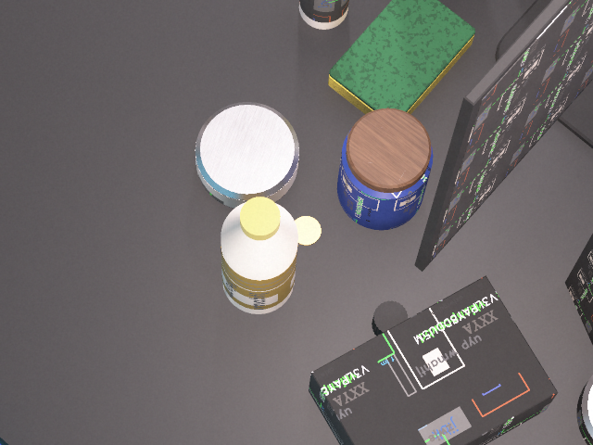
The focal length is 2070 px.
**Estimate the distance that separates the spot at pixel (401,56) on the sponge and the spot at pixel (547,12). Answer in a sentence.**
The distance is about 0.44 meters.

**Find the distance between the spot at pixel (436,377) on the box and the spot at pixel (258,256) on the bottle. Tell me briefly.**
roughly 0.17 meters

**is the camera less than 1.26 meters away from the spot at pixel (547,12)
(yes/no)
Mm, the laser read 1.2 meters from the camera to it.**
Yes.

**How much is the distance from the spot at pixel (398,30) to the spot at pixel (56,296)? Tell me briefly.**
0.34 meters

